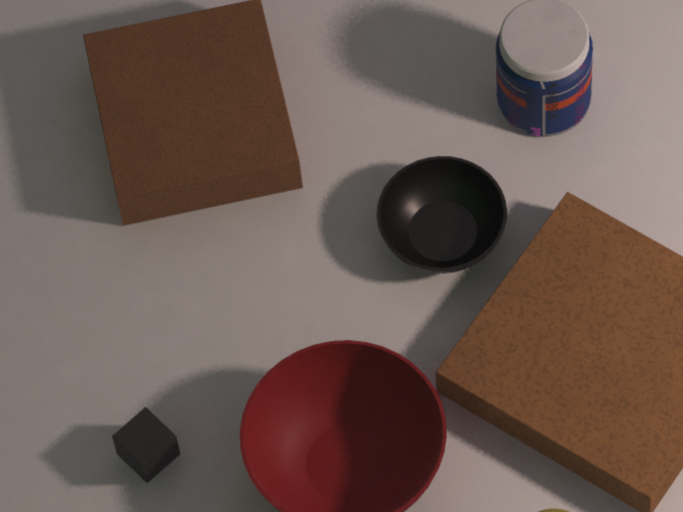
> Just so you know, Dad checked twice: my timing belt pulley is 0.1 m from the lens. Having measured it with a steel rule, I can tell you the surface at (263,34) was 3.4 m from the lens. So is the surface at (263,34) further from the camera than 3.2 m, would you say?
yep
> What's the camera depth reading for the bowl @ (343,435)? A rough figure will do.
3.2 m
